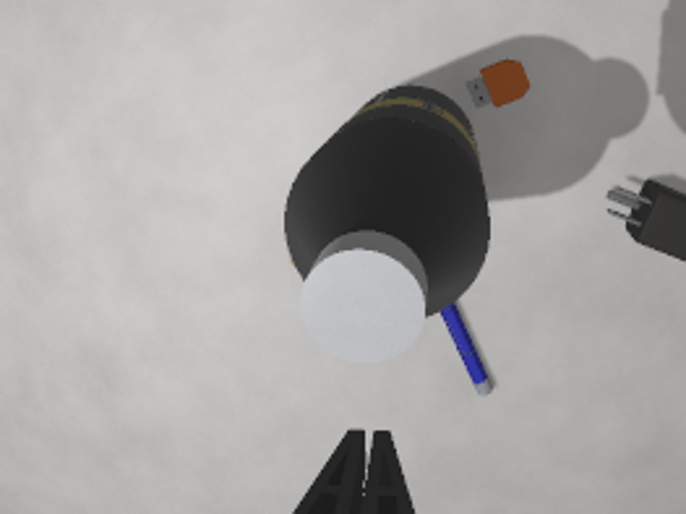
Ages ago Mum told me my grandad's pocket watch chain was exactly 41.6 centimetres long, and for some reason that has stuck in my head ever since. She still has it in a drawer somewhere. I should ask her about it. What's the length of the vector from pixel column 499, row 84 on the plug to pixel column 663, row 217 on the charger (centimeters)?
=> 10.6
